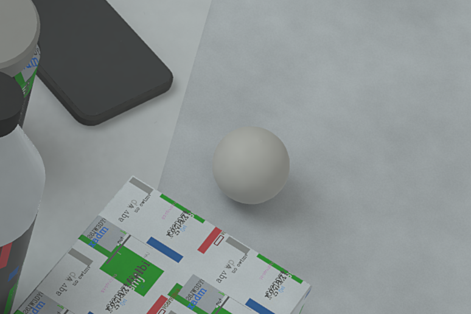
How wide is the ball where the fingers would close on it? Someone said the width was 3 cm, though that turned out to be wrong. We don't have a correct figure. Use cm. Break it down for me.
Depth ≈ 116.9 cm
Edges: (212, 165), (289, 165)
Size in pixels = 289 - 212 = 77 px
Focal length ≈ 2150 px
Actual size = depth × size in pixels / focal length = 116.9 × 77 / 2150 = 4.2 cm
